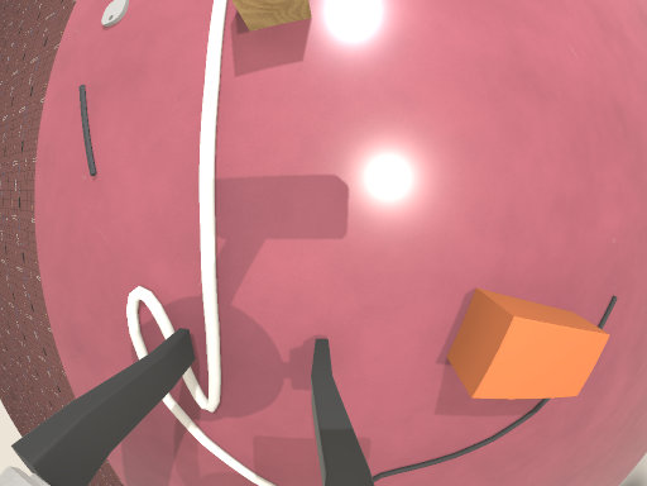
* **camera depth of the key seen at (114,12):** 4 inches
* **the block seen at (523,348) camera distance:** 3 inches
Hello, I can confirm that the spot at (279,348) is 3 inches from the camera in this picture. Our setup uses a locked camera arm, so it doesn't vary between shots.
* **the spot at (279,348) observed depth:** 3 inches
